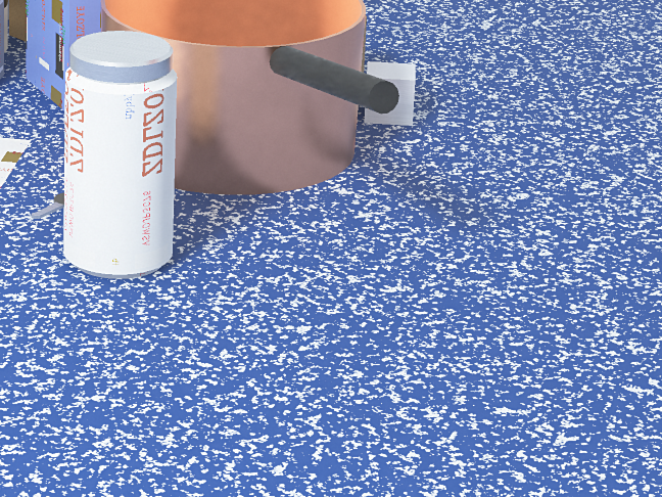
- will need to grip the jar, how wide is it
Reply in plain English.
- 0.07 m
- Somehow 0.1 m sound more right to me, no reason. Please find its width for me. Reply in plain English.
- Looks like 0.07 m.
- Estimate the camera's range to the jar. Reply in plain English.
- Roughly 1.52 m from the viewpoint.
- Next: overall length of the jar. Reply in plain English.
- It measures roughly 0.16 m.
